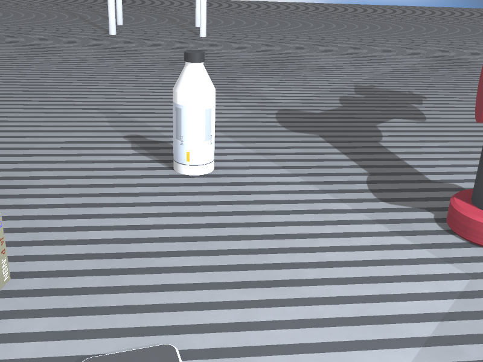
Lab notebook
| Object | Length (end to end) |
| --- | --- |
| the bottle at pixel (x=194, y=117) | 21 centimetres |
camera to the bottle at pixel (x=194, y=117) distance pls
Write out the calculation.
Physical span = 21.0 cm (given)
Edge pixels: (194, 50), (194, 175)
Span in the image = 175 - 50 = 125 px
Focal length: about 540 px
Depth = focal length * physical span / span in the image = 540 * 21.0 / 125 = 90.7 cm
